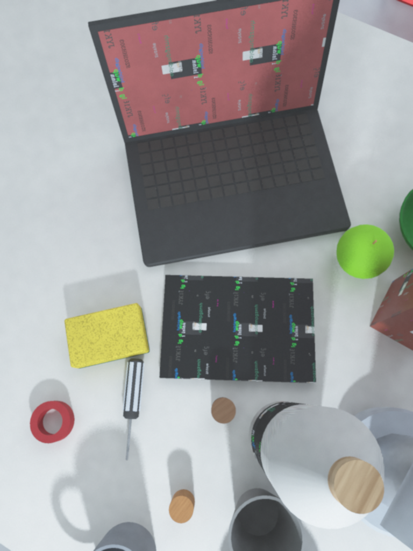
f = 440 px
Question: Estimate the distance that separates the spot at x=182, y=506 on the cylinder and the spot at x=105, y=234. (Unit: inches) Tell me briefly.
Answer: Roughly 15 in in a straight line.

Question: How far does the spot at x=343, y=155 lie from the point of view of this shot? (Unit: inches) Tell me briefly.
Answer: 26 in or so.

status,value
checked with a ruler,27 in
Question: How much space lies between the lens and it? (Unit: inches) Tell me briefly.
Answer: The depth is 27 in.

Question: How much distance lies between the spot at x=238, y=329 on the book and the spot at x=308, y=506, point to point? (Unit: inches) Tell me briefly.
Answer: I get 12 in.

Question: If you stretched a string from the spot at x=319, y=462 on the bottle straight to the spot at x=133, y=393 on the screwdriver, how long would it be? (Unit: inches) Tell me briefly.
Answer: Straight line: 13 in.

